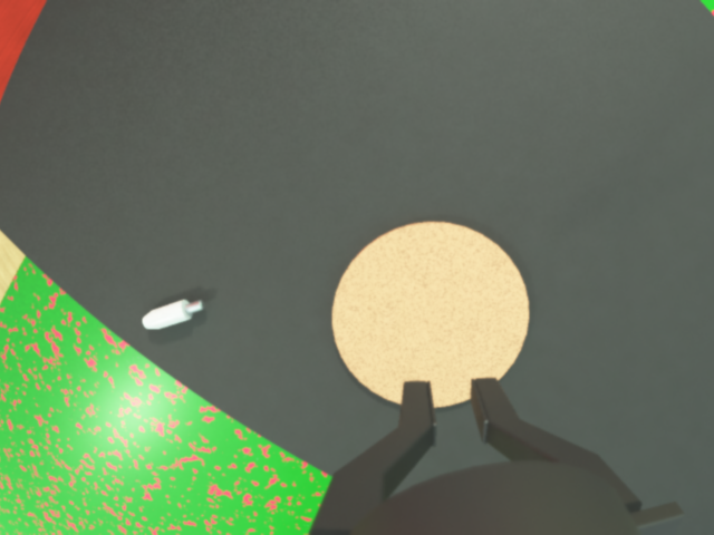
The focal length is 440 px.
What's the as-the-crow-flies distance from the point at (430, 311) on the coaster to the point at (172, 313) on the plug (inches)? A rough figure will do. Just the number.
5
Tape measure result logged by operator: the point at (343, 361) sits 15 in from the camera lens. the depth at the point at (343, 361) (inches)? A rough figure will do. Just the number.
15
